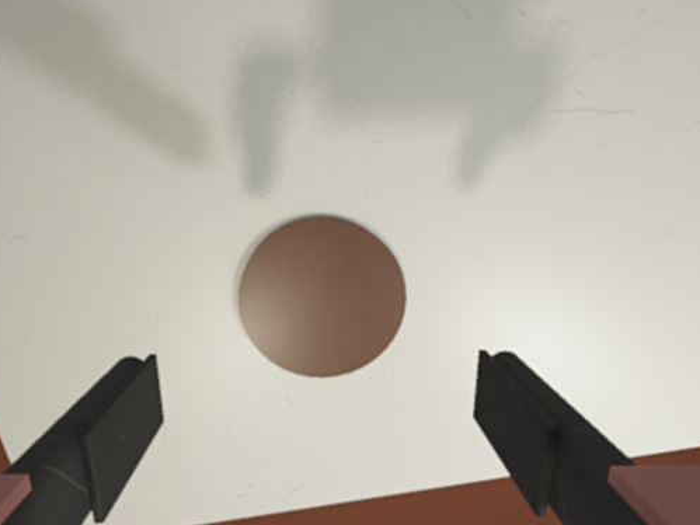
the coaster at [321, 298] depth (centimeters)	22.4
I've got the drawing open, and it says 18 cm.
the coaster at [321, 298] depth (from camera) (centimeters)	18
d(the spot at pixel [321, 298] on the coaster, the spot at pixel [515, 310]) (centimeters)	9.8
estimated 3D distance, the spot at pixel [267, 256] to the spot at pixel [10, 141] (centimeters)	12.3
